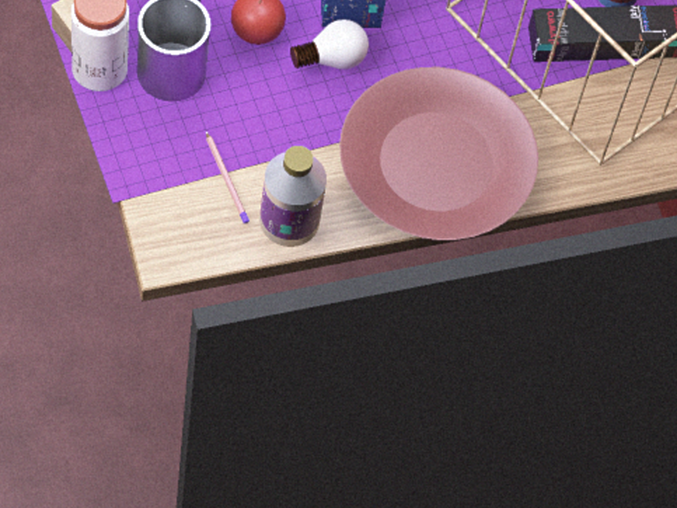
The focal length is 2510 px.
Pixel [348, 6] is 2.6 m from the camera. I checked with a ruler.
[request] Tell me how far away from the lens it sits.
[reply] Based on your figure, 2.6 m.
